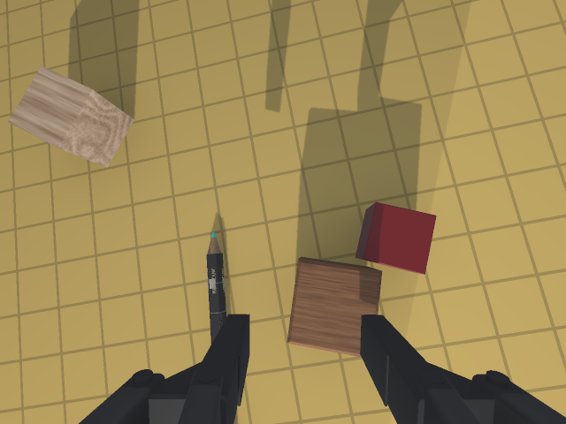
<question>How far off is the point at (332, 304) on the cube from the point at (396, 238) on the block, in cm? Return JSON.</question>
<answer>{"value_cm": 4.2}</answer>
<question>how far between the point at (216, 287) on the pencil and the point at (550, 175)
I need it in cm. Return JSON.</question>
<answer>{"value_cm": 18.7}</answer>
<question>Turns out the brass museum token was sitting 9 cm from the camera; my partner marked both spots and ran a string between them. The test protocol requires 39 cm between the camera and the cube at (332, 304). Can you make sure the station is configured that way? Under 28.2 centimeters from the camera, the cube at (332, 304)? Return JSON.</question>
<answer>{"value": true}</answer>
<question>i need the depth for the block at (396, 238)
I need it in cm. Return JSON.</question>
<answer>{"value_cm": 12.8}</answer>
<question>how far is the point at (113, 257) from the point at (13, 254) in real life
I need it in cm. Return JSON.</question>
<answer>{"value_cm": 6.7}</answer>
